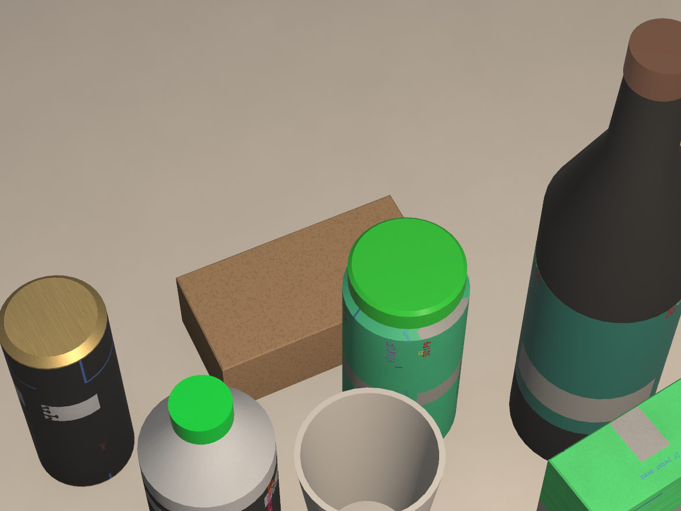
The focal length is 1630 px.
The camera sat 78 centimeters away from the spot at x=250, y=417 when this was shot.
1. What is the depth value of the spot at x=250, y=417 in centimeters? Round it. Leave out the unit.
78
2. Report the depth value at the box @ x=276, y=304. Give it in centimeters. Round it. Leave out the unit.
89
